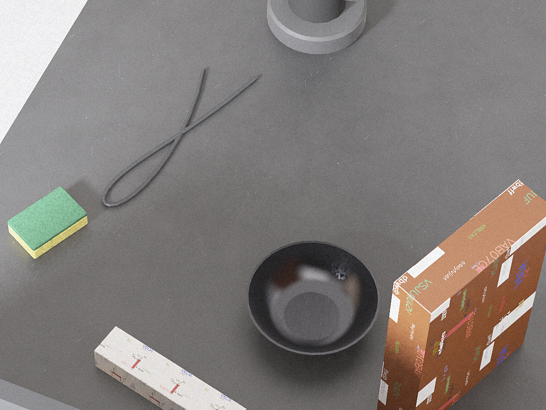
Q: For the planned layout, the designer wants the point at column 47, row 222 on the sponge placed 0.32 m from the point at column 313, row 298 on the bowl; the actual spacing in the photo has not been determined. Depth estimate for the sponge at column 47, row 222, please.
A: 2.57 m.
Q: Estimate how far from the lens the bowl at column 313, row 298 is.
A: 2.54 m.
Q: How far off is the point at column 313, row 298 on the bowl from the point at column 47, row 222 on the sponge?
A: 0.35 m.
